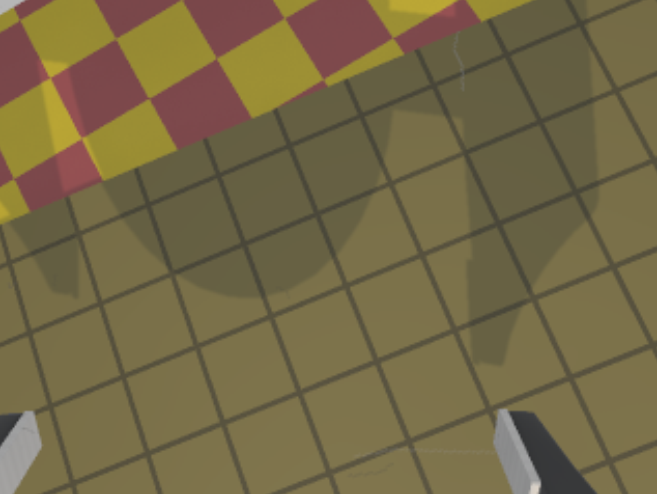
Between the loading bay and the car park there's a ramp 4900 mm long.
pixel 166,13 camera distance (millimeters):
194
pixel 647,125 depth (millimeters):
165
